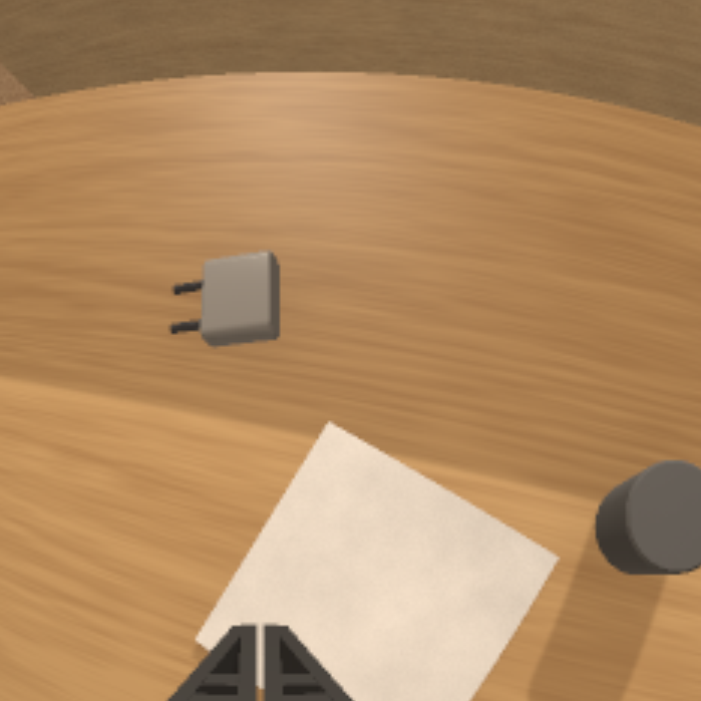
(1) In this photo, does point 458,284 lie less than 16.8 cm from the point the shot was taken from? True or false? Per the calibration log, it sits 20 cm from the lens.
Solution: False.
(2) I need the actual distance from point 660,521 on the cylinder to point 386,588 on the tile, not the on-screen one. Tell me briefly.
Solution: It comes to 8 cm.
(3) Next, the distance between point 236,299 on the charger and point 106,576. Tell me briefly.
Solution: I get 10.5 cm.
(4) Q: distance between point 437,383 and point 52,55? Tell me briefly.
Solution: I get 57.6 cm.
